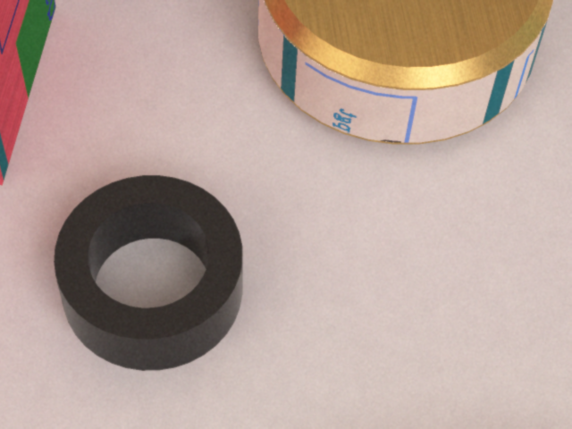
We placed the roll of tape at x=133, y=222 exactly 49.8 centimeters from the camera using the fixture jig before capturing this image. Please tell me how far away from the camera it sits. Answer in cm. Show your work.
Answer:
Distance ≈ 49.8 cm, as given
Answer: 49.8 cm
